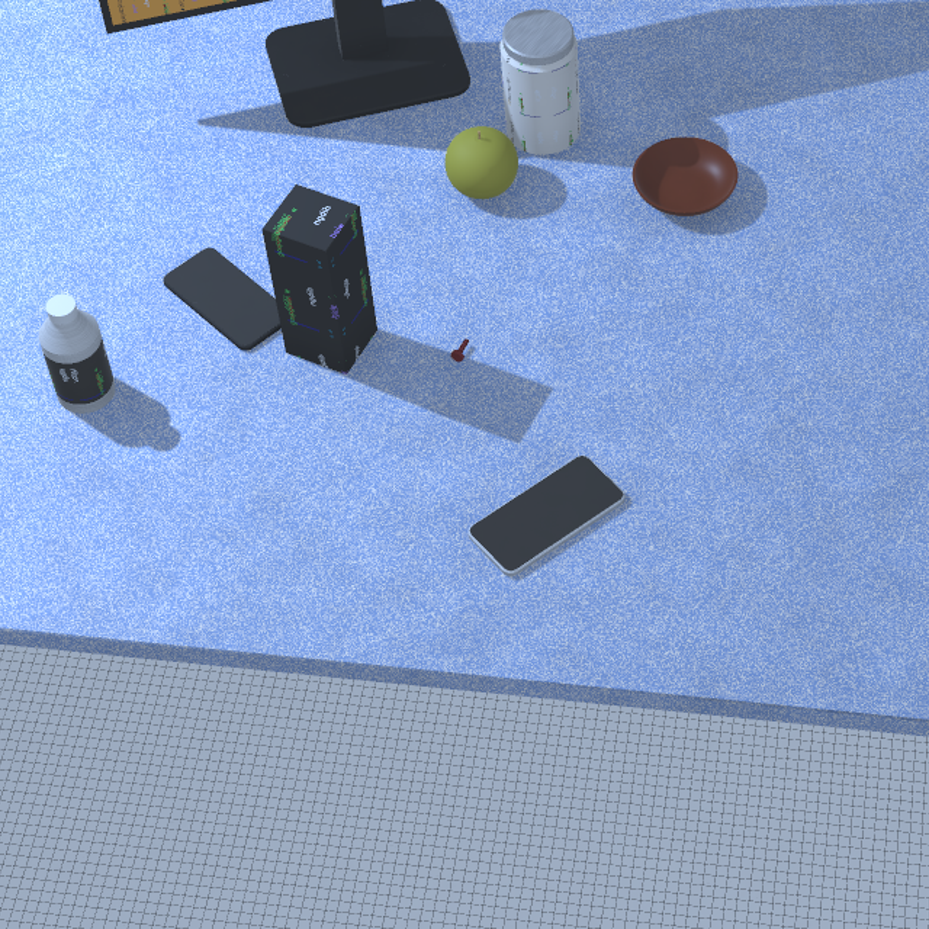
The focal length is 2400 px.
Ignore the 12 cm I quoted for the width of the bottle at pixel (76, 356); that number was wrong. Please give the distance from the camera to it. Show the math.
True span ~ 6.0 cm
Endpoints: (47, 362), (104, 344)
Apparent span = sqrt((104 - 47)**2 + (362 - 344)**2) = 60 px
Depth = focal length * true span / apparent span = 2400 * 6.0 / 60 = 240.0 cm
